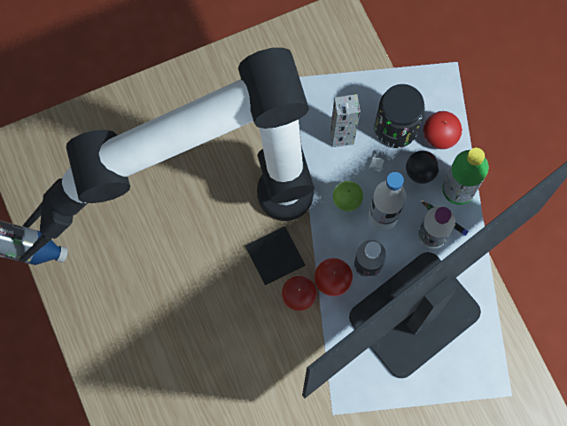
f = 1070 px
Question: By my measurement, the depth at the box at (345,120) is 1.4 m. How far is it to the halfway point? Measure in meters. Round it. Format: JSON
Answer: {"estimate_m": 0.7}

